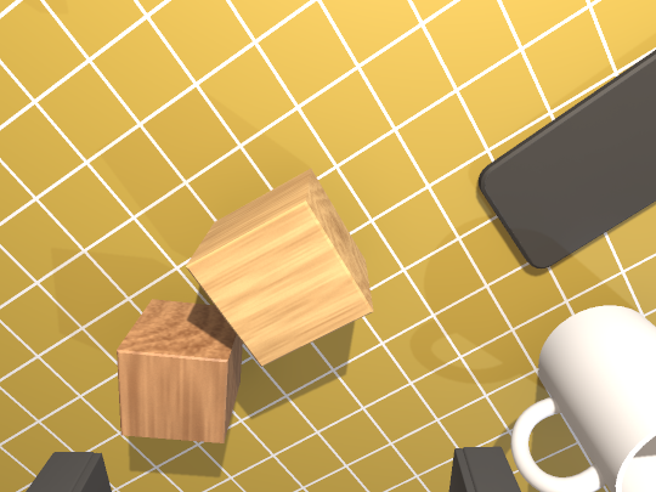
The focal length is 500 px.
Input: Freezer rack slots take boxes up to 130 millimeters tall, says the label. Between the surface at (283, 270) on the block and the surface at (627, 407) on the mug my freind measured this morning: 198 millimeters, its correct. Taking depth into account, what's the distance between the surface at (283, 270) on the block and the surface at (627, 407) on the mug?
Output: 198 millimeters
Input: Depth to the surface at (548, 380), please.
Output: roughly 335 millimeters
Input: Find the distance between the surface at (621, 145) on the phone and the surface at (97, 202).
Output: roughly 313 millimeters
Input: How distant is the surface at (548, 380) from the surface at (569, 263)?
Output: roughly 83 millimeters
